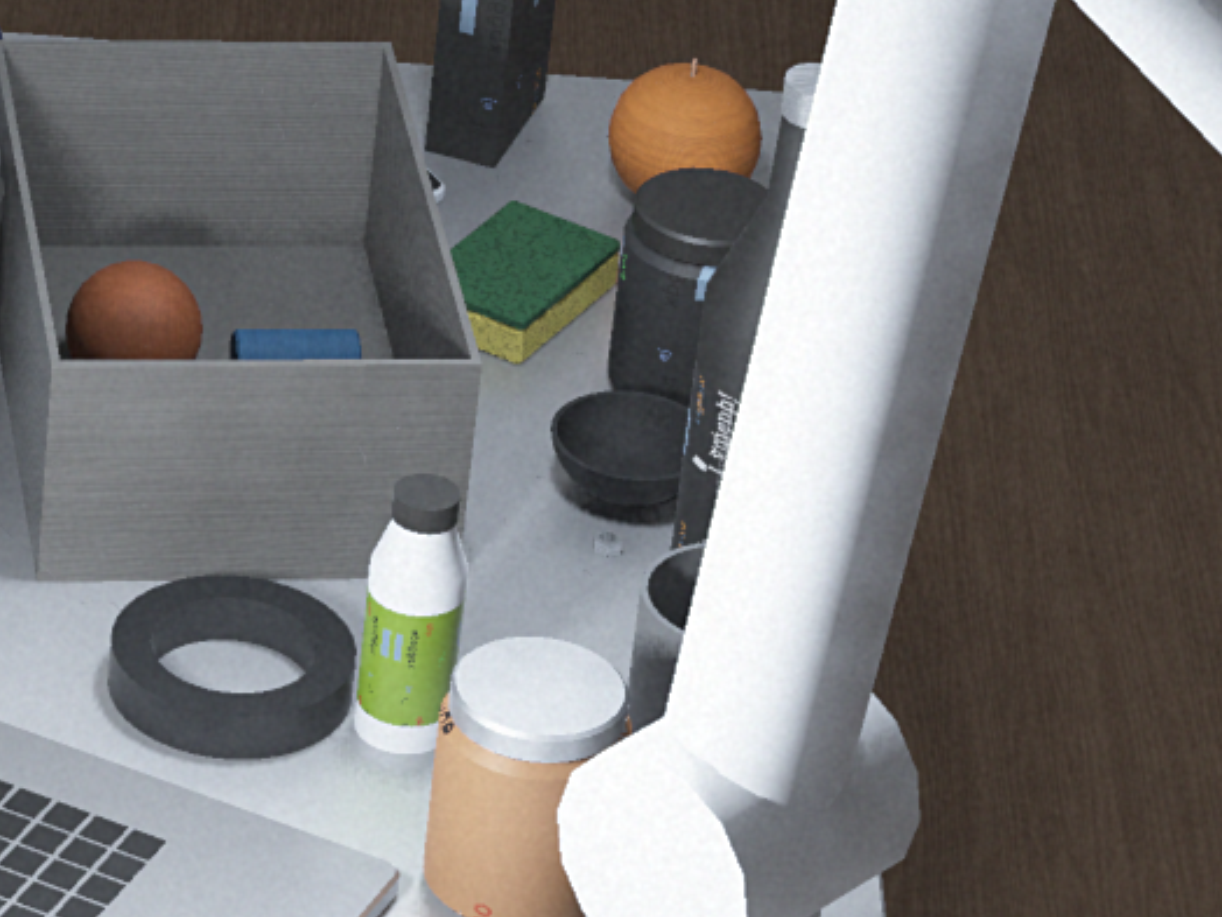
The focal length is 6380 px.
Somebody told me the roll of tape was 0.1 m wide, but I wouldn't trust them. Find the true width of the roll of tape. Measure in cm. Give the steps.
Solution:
Distance ≈ 289.8 cm
Opposite edges: (111, 656), (353, 678)
Size in the image = √((353 - 111)² + (678 - 656)²) = 243 px
True size = distance · size in the image / focal length = 289.8 · 243 / 6380 = 11.0 cm
